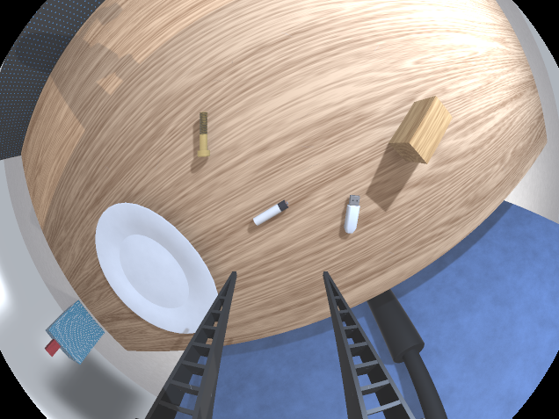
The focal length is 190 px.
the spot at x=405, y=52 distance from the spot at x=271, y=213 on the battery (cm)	29
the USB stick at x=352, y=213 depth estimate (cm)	22.2
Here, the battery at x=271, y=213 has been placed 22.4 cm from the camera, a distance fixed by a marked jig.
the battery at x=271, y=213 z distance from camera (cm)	22.4
